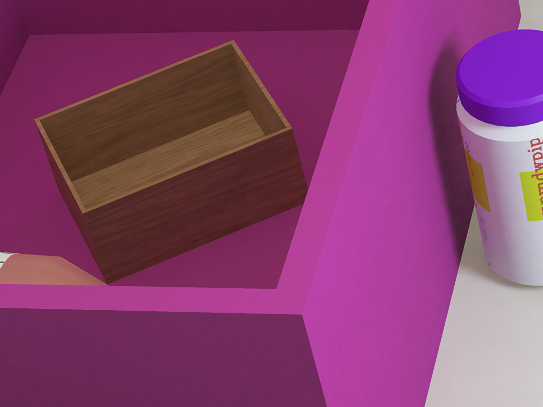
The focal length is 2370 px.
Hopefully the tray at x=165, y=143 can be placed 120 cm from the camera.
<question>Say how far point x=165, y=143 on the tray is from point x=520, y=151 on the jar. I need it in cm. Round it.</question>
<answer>26 cm</answer>
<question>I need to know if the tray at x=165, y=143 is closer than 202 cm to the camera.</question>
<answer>Yes.</answer>
